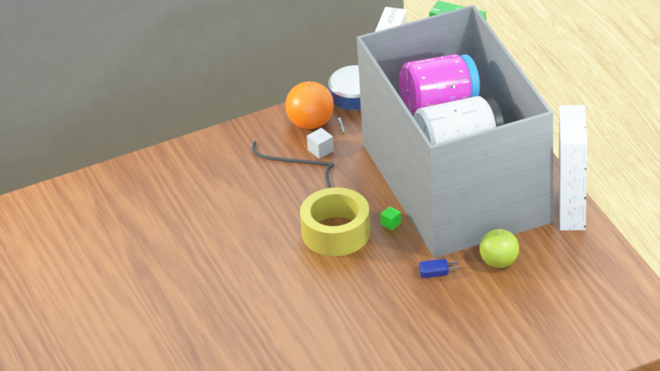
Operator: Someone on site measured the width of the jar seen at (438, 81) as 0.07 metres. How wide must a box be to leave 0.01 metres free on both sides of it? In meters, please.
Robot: 0.09 metres
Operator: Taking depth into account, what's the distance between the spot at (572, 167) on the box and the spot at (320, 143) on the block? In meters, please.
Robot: 0.44 metres
